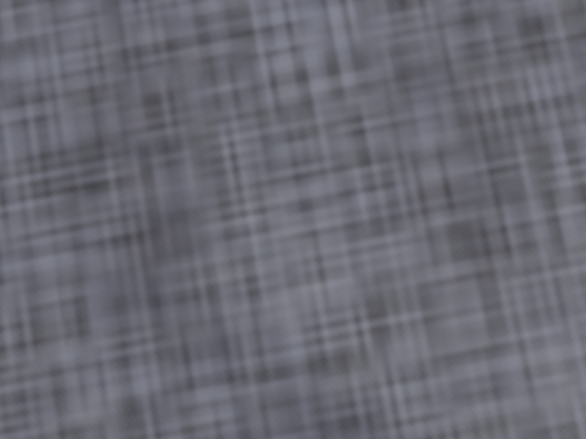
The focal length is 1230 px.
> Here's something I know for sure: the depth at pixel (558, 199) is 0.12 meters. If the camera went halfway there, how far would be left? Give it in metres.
0.06 meters
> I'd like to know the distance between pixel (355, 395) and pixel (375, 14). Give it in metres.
~0.038 meters
